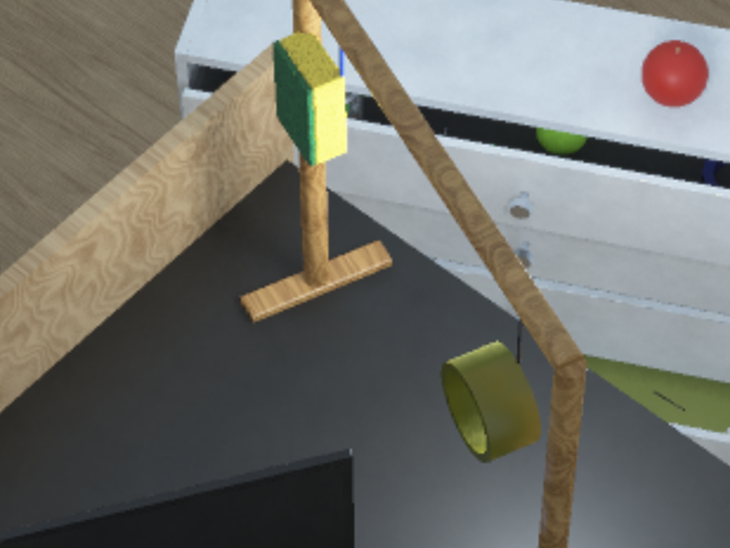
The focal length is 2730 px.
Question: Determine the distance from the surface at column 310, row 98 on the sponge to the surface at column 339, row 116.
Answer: approx 0.05 m

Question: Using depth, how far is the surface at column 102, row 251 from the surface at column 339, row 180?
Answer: Close to 0.57 m.

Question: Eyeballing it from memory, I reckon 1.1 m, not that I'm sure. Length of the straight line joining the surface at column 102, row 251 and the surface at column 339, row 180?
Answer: ~0.57 m

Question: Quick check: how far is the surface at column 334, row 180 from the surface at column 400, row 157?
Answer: It comes to 0.1 m.

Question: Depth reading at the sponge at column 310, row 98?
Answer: Somewhere near 2.44 m.

